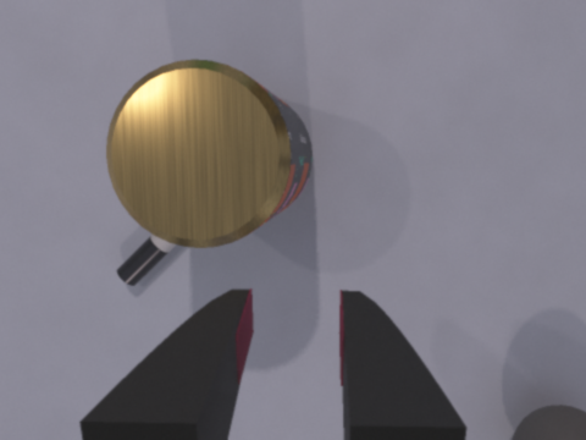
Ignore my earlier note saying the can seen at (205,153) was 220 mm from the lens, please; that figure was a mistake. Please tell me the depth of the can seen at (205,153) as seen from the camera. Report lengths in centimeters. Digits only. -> 21.6
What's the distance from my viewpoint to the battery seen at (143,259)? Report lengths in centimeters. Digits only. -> 32.5
